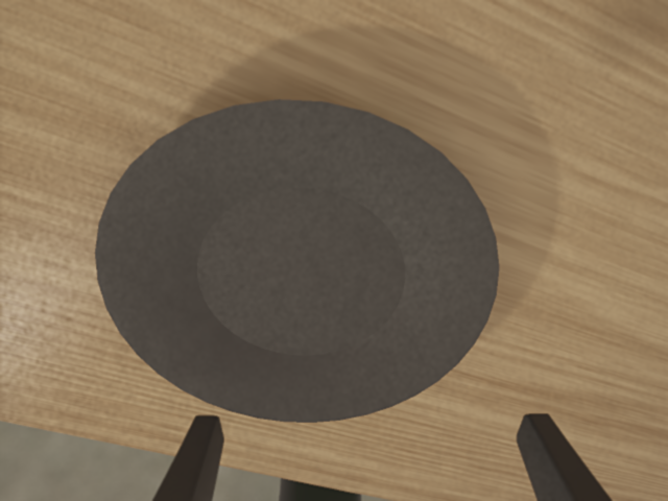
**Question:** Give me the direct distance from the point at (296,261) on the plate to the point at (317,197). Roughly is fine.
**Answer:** ~3 centimeters

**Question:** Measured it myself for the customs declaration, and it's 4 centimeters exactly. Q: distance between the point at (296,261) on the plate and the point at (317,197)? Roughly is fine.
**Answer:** 4 centimeters

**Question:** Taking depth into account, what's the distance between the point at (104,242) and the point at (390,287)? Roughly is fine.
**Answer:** ~15 centimeters

